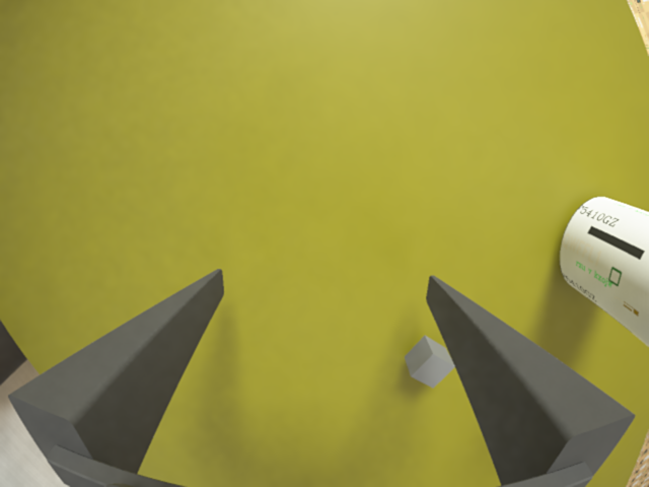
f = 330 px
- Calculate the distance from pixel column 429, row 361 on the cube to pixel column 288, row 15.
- 8.2 in
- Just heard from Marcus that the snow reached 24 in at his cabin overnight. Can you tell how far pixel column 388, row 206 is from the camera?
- The depth is 6.9 in.
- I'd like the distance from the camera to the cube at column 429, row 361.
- It's 7.2 in away.
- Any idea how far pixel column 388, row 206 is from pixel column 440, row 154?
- roughly 1.6 in
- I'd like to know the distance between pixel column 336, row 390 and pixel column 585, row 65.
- Roughly 10.8 in.
